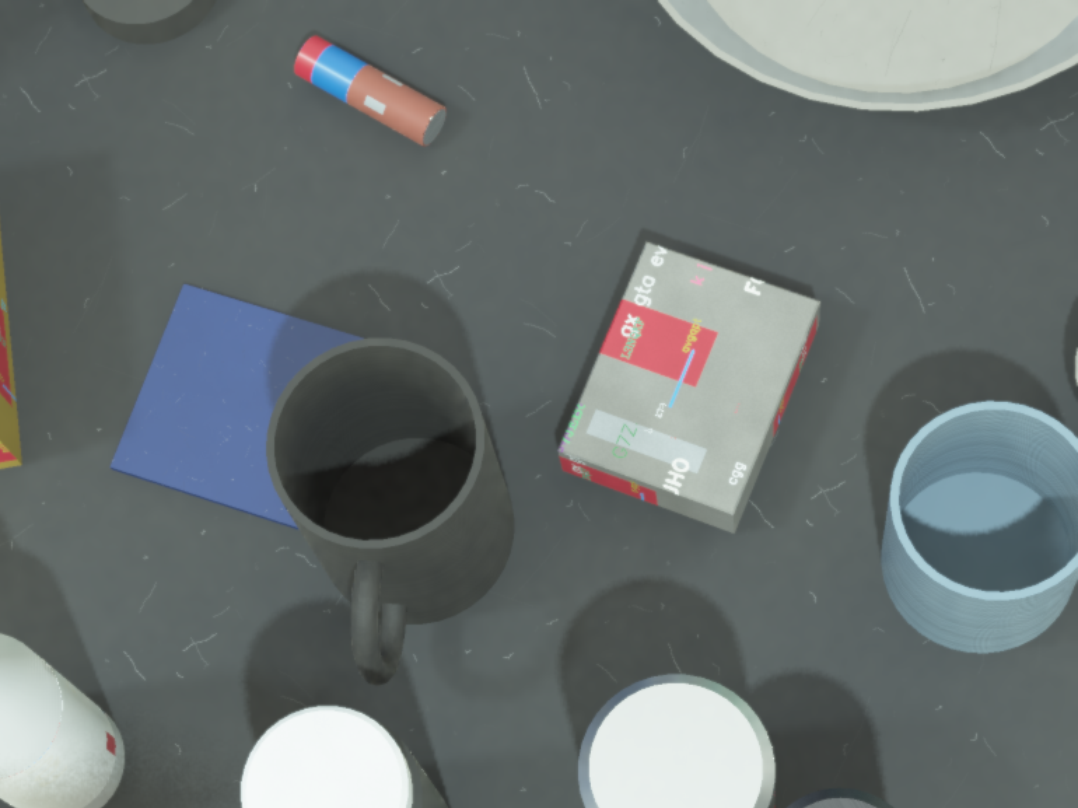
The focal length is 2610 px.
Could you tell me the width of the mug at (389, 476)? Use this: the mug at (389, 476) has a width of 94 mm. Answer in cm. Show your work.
Actual size ≈ 9.4 cm, as given
There's nothing to calculate: the width is 9.4 cm.
